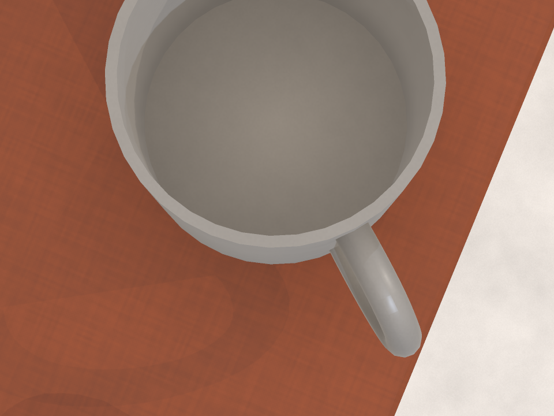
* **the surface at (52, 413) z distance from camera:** 52.4 centimeters
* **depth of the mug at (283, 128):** 52.7 centimeters
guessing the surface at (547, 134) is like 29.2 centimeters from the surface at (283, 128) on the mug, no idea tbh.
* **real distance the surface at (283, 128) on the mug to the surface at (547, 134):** 75.5 centimeters
